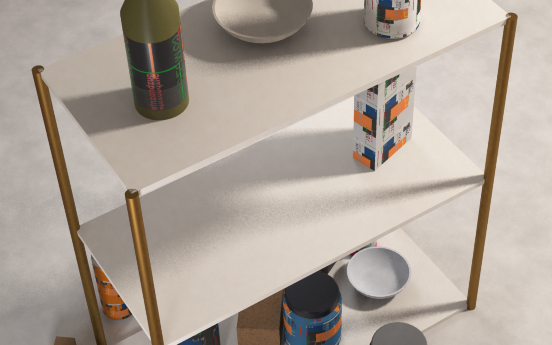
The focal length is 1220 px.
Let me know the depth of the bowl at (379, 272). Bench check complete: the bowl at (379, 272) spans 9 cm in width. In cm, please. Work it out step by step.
Physical span = 9.0 cm (given)
Endpoints: (347, 272), (411, 272)
Apparent span = 411 − 347 = 64 px
Depth = focal length × physical span ÷ apparent span = 1220 × 9.0 ÷ 64 = 171.6 cm
